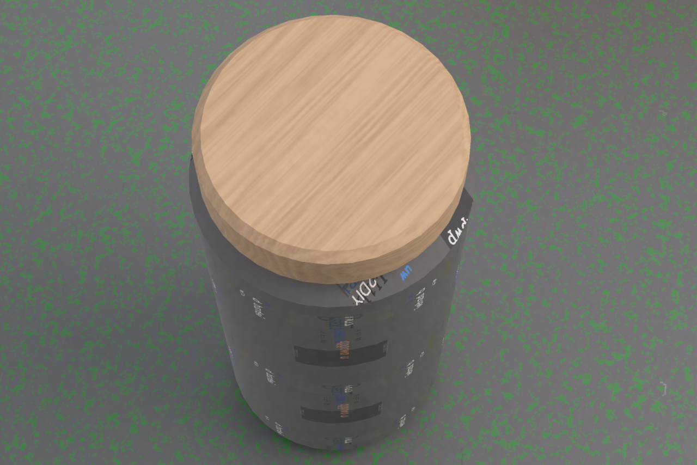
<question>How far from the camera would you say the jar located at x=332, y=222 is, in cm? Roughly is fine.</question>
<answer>Approx. 27 cm</answer>
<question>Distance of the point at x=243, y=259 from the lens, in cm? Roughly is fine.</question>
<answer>Approx. 29 cm</answer>
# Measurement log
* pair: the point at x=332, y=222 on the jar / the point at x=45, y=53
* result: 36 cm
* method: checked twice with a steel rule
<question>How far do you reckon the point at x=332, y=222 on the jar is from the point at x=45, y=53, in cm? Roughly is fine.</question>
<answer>36 cm</answer>
